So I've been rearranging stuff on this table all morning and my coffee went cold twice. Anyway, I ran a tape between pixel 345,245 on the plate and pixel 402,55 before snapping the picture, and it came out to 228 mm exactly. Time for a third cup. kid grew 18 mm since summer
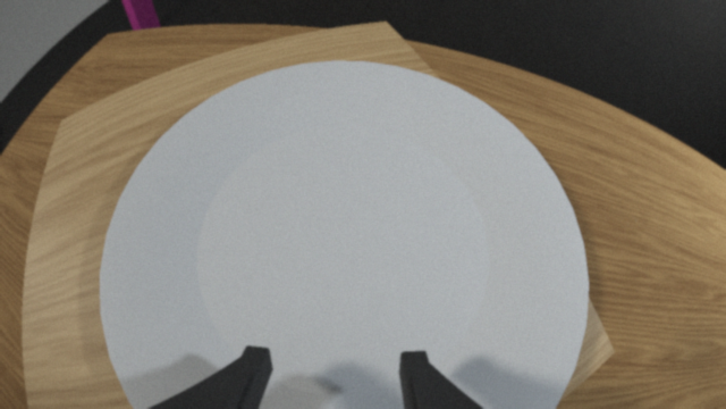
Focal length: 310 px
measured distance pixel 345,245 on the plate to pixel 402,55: 228 mm.
